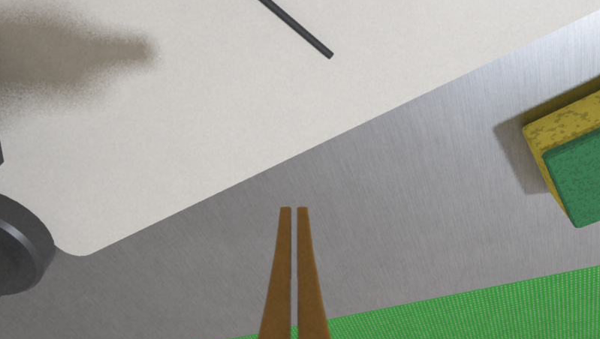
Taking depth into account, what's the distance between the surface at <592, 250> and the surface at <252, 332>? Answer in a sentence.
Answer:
The distance from the surface at <592, 250> to the surface at <252, 332> is 26.1 centimetres.
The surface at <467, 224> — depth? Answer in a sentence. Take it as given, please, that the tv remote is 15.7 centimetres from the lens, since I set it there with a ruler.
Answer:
Seen from the camera, the surface at <467, 224> lies at a depth of 28.2 centimetres.
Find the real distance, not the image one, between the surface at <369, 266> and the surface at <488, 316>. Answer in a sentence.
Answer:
In the real scene, the surface at <369, 266> and the surface at <488, 316> are separated by 142 centimetres, point to point.
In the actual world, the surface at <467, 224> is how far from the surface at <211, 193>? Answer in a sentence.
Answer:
Between the surface at <467, 224> and the surface at <211, 193>, the distance is 16.7 centimetres.
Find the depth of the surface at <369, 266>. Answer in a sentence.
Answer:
The camera sees the surface at <369, 266> at a depth of 30.8 centimetres.
